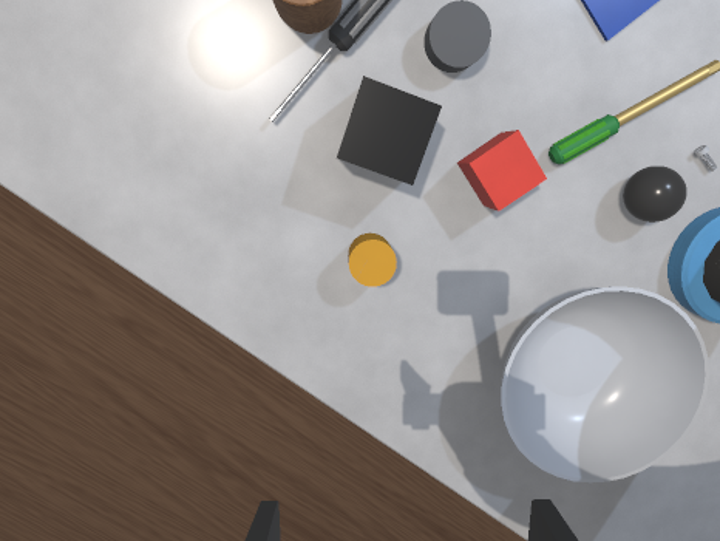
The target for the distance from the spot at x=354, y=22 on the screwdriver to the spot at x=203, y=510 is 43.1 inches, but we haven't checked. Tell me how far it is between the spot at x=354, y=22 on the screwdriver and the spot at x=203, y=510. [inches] about 51.9 inches
